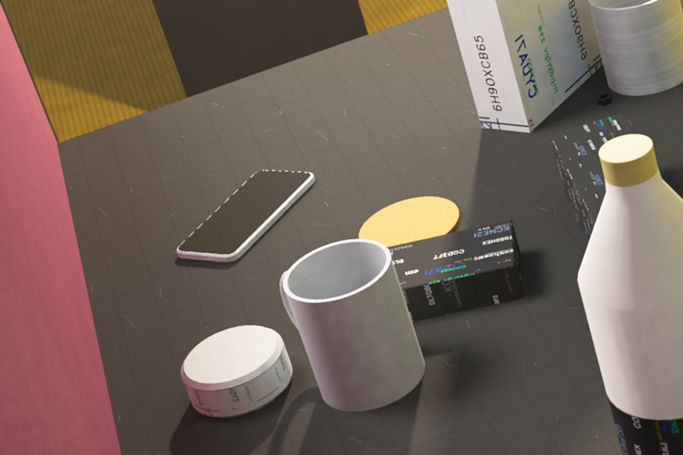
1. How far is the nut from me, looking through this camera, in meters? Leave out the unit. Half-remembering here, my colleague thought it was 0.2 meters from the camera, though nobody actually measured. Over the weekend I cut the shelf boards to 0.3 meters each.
1.7
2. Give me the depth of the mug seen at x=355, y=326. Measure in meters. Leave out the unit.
1.4
